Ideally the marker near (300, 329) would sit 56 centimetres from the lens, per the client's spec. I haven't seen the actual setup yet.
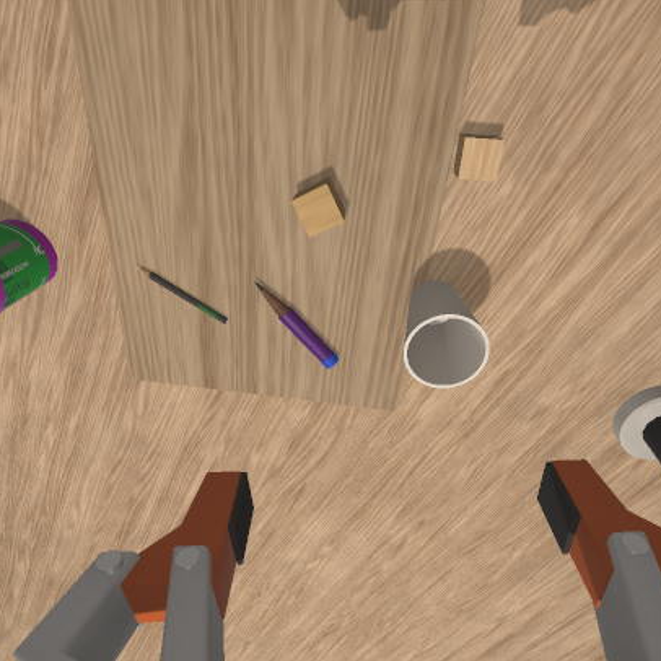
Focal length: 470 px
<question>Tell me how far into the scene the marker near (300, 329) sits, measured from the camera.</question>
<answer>About 48.4 centimetres from the camera.</answer>
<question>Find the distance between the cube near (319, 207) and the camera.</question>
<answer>Approximately 41.1 centimetres.</answer>
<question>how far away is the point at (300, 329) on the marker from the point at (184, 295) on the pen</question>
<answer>roughly 12.1 centimetres</answer>
